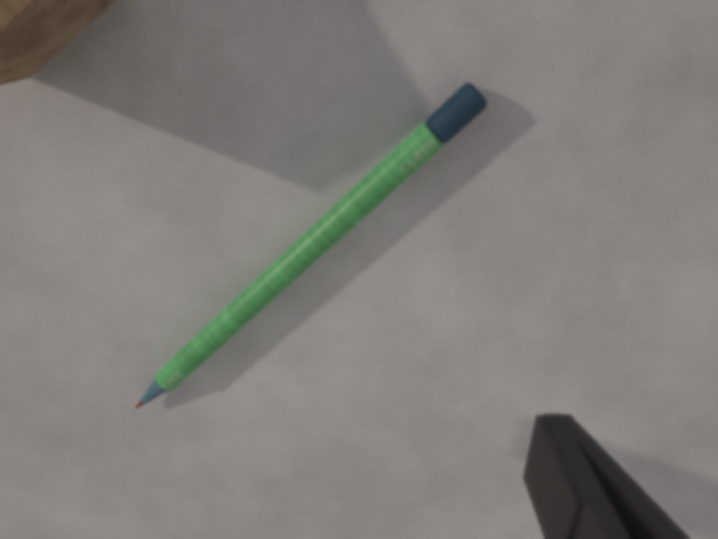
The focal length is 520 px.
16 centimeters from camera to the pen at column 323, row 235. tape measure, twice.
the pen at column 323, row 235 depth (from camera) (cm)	16
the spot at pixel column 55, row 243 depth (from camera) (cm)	17.3
